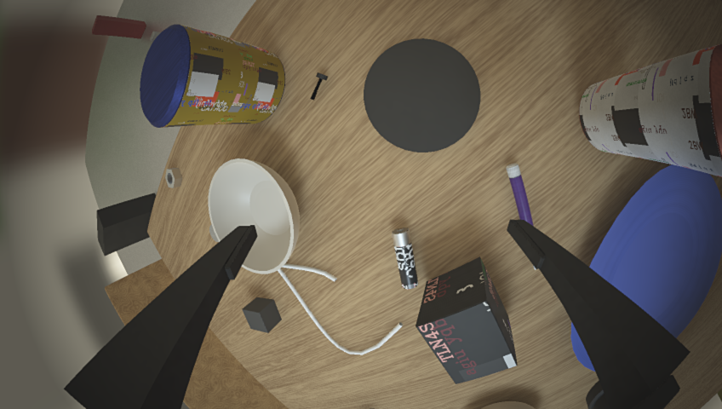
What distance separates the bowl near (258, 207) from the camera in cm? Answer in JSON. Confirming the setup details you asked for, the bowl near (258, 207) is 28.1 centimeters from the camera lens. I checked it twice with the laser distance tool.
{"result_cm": 28.1}

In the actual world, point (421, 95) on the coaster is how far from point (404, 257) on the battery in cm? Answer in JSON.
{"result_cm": 13.9}

